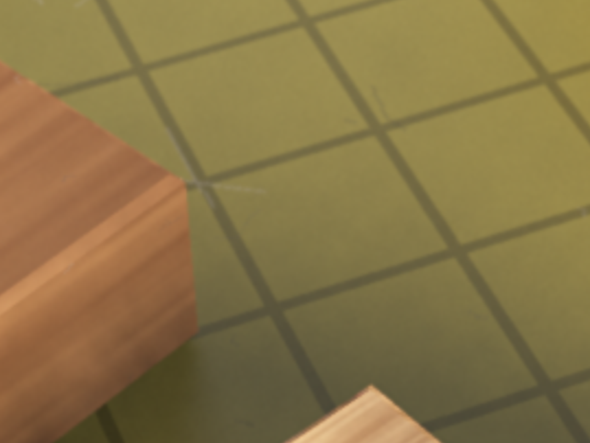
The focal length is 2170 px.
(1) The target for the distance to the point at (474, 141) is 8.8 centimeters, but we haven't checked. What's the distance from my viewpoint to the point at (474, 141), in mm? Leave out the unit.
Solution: 306
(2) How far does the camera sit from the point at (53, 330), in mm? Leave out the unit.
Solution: 256
